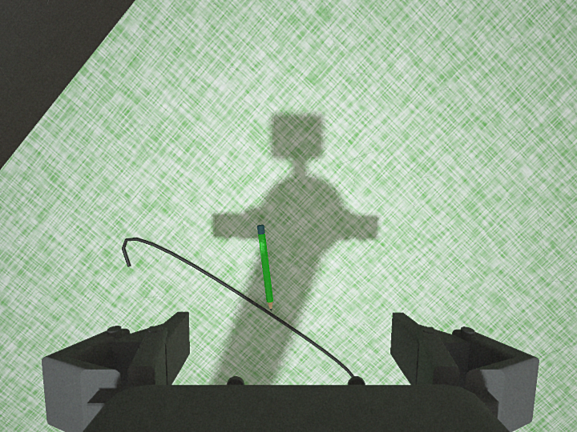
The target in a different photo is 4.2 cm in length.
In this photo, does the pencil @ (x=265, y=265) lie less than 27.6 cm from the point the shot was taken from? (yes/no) no
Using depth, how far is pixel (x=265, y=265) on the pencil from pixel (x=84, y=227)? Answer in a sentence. A string stretched from pixel (x=265, y=265) on the pencil to pixel (x=84, y=227) would measure 22.6 cm.
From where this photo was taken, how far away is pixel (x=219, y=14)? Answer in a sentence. The camera is separated from pixel (x=219, y=14) by 32 cm.
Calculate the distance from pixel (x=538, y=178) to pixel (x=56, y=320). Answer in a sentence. The distance from pixel (x=538, y=178) to pixel (x=56, y=320) is 62.2 cm.
